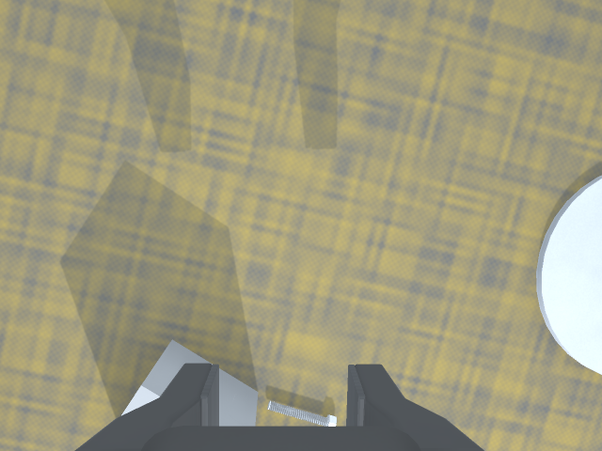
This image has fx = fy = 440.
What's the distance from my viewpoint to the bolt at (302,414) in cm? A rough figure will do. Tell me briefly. 20 cm from the camera.
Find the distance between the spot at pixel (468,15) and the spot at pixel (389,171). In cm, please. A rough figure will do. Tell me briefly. About 7 cm.
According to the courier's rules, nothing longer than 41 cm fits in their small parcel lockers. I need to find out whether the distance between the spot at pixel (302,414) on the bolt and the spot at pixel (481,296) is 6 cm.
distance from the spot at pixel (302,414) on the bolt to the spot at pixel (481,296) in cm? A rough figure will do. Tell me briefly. That's roughly 10 cm.
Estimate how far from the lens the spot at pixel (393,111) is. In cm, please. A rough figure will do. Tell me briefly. It's roughly 19 cm from the lens.
